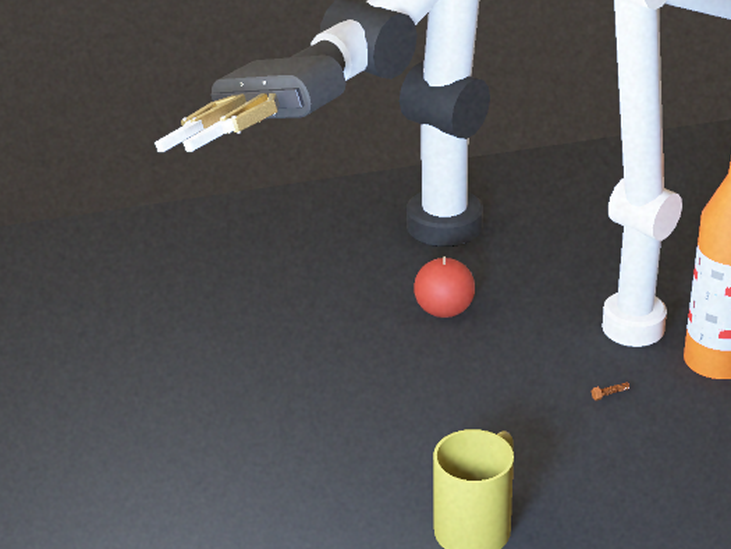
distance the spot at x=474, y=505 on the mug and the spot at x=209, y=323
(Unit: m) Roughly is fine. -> 0.5 meters
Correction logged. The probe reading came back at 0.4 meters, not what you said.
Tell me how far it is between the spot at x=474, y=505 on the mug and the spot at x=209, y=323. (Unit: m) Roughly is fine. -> 0.4 meters
